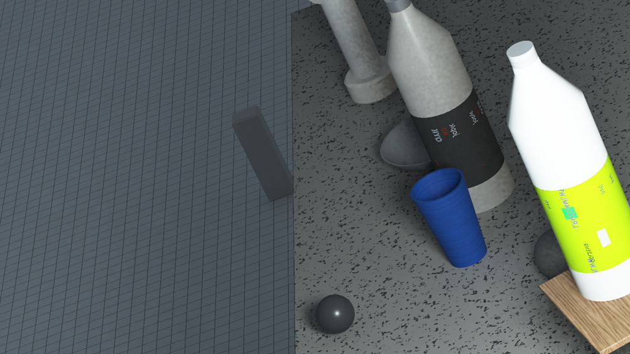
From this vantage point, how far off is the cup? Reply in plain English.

In camera coordinates, the cup has a depth of 11.2ft.

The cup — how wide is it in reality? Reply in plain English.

Measured across, the cup comes to 0.2ft.

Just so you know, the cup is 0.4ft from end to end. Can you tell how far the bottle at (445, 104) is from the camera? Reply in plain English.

In camera coordinates, the bottle at (445, 104) has a depth of 11.2ft.

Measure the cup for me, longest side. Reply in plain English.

The span of the cup along its longest direction is 0.4ft.

